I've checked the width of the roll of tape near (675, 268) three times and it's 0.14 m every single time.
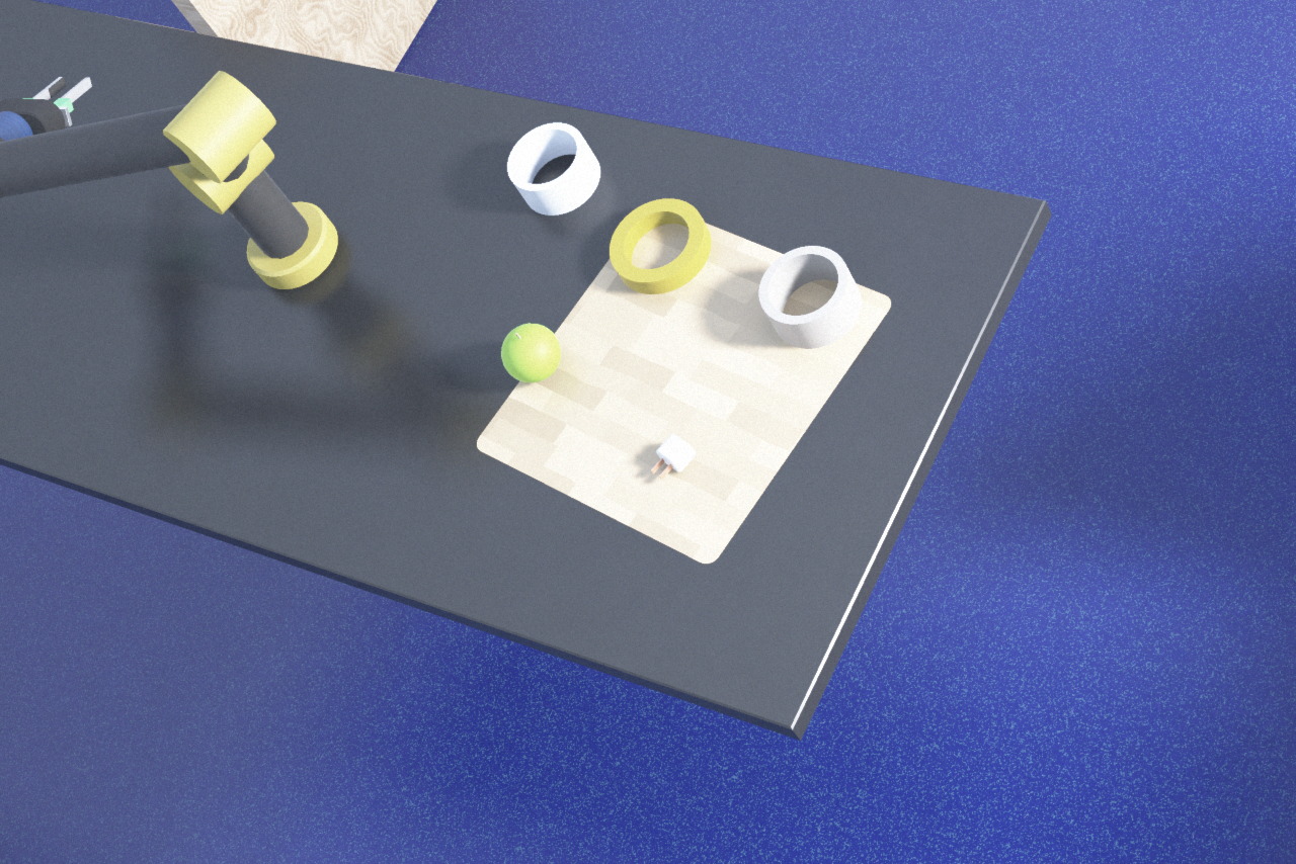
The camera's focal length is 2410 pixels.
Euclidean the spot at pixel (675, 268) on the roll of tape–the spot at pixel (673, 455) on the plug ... 0.3 m
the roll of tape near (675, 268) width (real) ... 0.14 m
